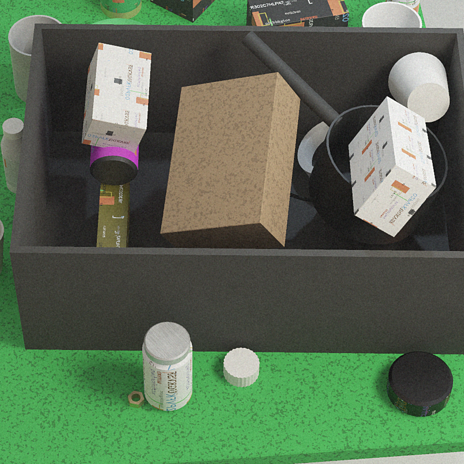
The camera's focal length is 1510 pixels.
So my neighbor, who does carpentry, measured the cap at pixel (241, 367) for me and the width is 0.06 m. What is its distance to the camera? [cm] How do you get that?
True span ≈ 6.0 cm (as stated)
Edges: (223, 367), (259, 367)
Span in pixels = 259 − 223 = 36 px
Depth = focal length × true span ÷ span in pixels = 1510 × 6.0 ÷ 36 = 251.7 cm
